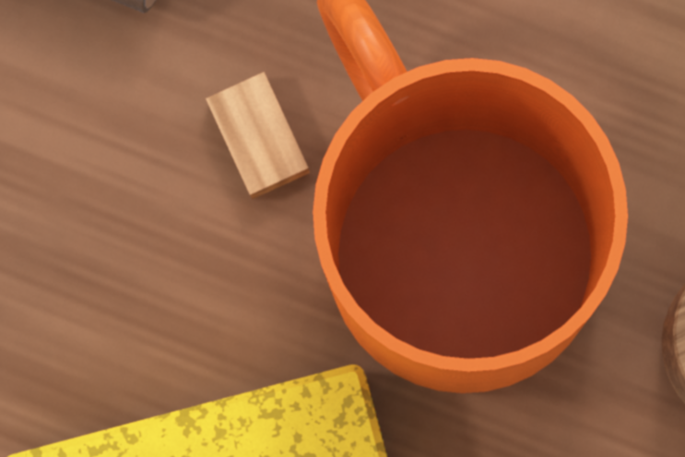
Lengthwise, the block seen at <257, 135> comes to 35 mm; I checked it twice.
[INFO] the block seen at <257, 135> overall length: 35 mm.
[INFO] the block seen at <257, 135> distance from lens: 886 mm.
